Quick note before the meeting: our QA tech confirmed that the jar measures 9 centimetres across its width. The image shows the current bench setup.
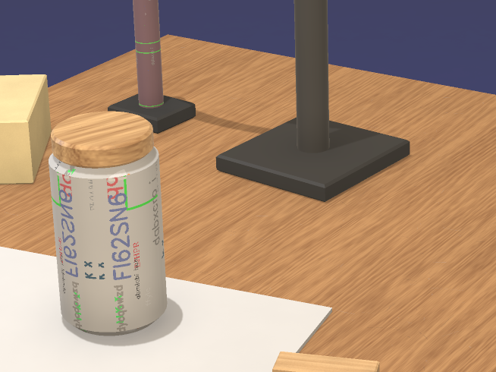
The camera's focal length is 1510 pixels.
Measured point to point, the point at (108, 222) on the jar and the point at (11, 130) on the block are 38 centimetres apart.
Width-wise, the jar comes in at 9 centimetres.
